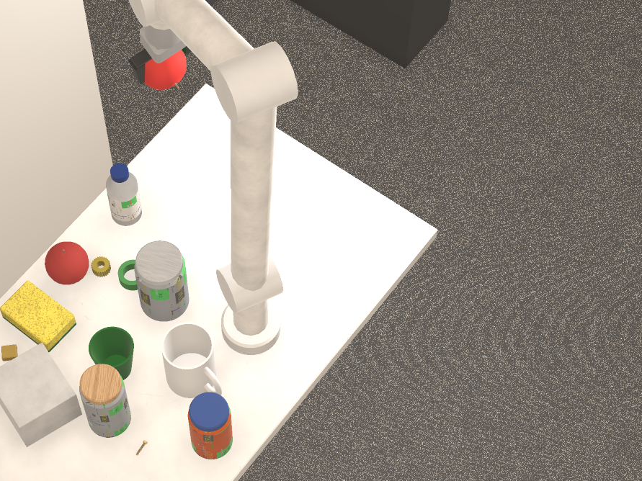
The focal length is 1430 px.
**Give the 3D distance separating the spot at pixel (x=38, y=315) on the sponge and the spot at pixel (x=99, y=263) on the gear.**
~0.14 meters

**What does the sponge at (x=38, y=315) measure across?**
~0.07 meters

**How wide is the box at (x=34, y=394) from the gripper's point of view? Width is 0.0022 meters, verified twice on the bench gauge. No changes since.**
About 0.1 meters, going by the photo. Is 0.0022 meters a typo?

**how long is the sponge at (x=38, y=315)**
~0.11 meters

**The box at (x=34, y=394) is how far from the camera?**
~2.2 meters

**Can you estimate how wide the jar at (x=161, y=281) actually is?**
~0.08 meters

